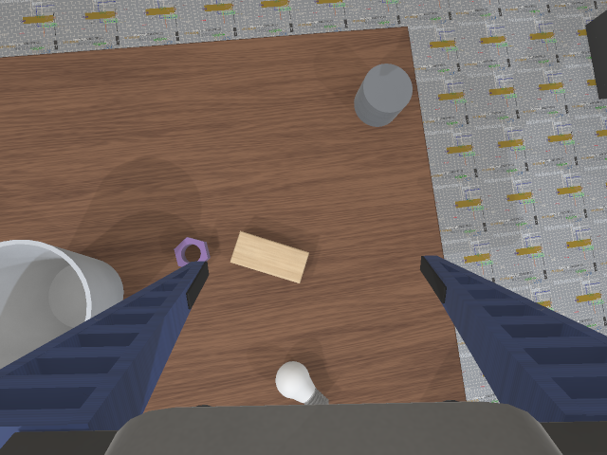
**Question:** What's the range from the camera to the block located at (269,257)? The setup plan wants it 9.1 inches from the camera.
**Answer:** About 12 inches

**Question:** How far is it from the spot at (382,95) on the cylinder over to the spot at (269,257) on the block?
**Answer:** About 6.8 inches

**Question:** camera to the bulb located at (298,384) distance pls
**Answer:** About 11.4 inches

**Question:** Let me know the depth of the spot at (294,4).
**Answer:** About 40.1 inches

